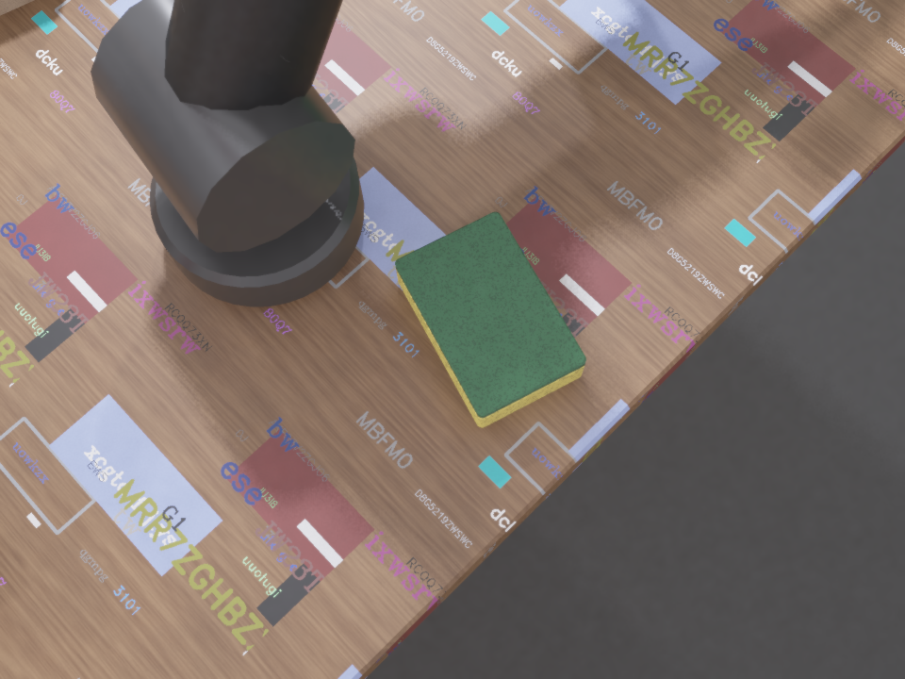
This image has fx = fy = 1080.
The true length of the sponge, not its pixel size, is 0.093 m.
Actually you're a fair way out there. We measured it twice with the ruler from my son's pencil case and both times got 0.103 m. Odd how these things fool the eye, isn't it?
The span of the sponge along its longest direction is 0.103 m.
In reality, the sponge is 0.068 m wide.
